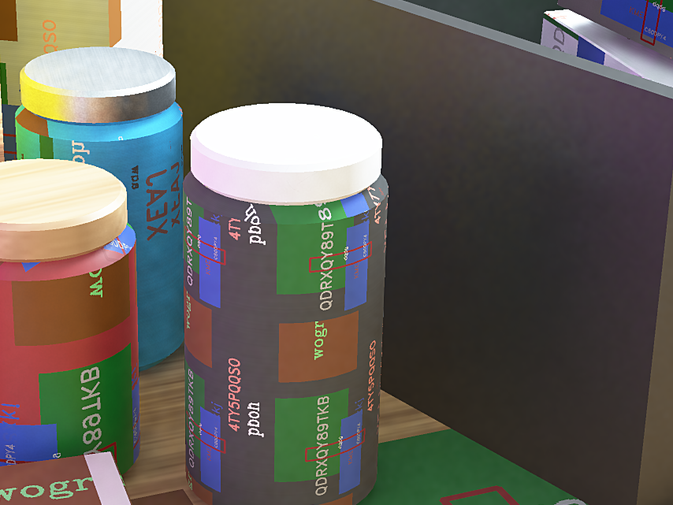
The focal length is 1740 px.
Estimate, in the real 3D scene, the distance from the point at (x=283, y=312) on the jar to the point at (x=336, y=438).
2.3 inches
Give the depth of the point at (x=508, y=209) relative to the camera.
26.2 inches
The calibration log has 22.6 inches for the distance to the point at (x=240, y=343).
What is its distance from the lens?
22.6 inches
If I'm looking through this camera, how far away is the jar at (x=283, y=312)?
22.3 inches
